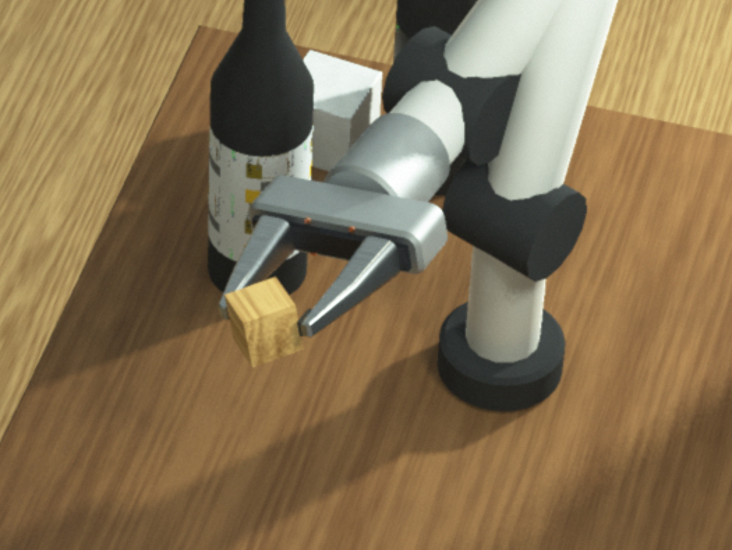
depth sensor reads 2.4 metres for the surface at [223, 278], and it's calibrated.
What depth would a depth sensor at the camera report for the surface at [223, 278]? 2.4 metres.
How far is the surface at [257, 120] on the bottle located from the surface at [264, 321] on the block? 0.28 metres.
